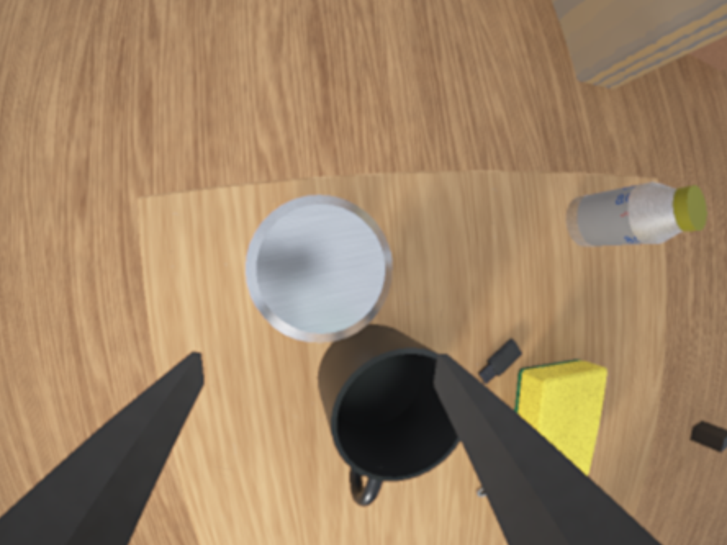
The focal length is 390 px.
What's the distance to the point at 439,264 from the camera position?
11.2 inches
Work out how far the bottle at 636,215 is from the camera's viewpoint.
9 inches
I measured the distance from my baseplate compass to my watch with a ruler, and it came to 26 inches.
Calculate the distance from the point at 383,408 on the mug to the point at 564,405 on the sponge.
5.7 inches
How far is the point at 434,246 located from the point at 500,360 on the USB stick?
4.1 inches
